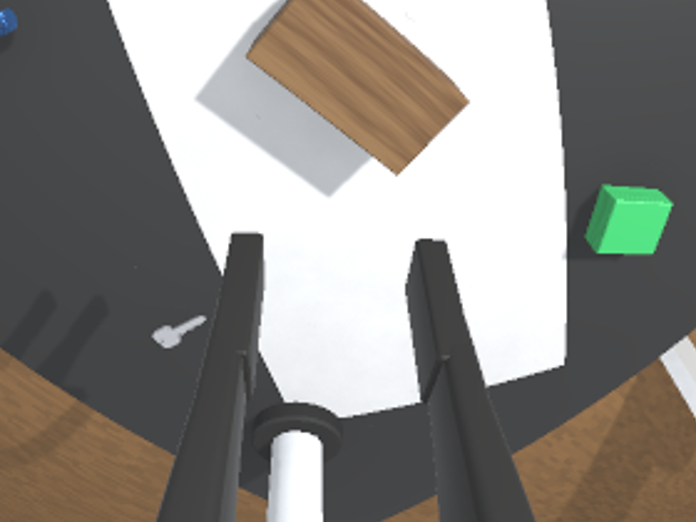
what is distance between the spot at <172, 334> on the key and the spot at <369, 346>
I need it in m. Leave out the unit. 0.167
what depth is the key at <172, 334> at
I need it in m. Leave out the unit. 0.435
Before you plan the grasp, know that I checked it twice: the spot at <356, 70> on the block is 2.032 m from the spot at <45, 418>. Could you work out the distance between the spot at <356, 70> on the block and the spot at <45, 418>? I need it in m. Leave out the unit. 2.032
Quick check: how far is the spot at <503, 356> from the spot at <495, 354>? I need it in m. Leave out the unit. 0.009
